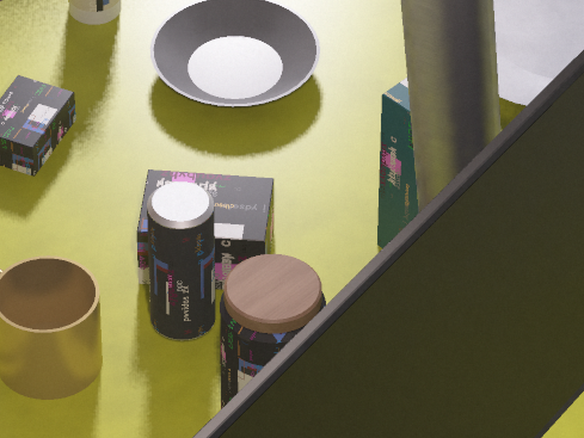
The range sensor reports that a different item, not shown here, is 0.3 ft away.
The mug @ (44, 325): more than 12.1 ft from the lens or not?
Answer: No.
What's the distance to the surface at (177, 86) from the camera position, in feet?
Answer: ~10 ft.
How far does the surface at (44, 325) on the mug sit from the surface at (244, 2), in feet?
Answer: ~1.4 ft.
